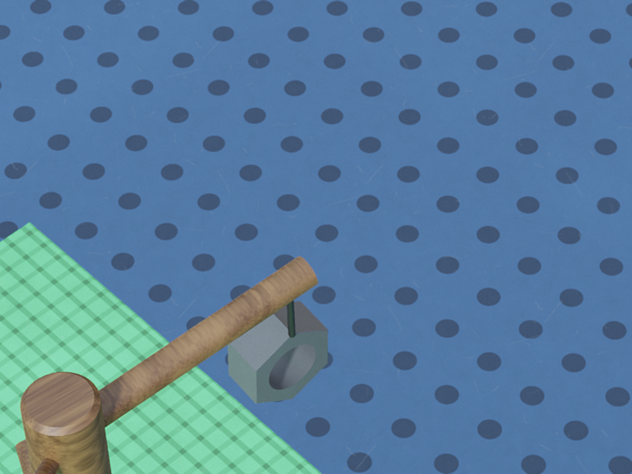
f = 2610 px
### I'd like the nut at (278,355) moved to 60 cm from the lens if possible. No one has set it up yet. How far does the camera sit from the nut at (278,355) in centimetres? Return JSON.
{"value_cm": 92.1}

